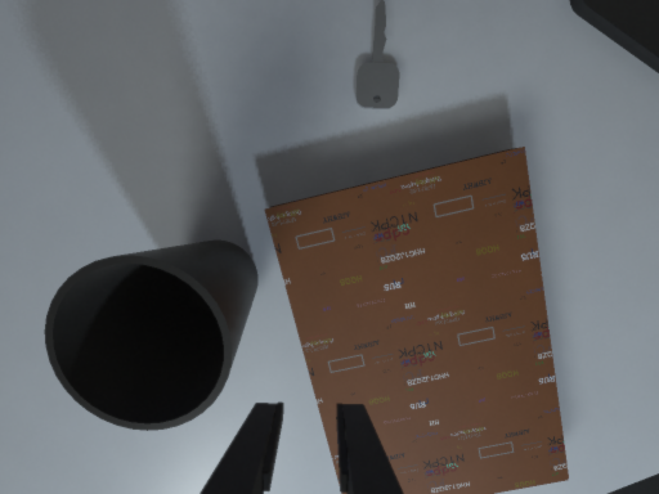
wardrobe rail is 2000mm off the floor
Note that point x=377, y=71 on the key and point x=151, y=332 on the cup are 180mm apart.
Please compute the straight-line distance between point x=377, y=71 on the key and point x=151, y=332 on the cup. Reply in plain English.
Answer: 180mm
